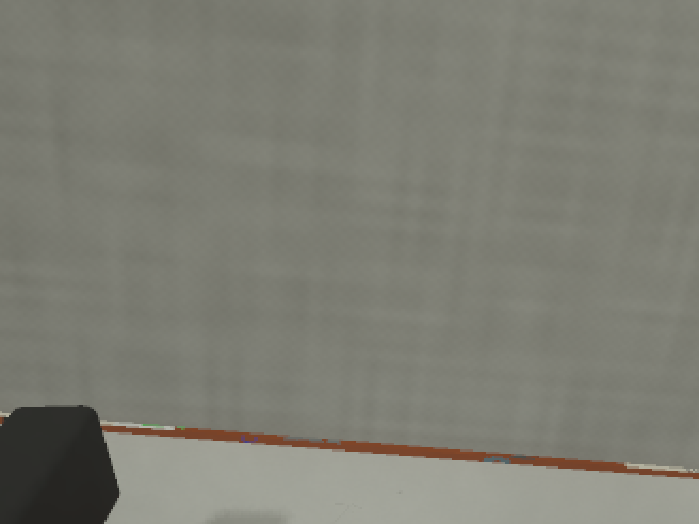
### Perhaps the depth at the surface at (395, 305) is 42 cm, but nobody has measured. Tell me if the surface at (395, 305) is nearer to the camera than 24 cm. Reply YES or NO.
YES

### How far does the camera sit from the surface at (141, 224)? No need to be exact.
14 cm

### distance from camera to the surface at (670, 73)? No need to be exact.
11 cm

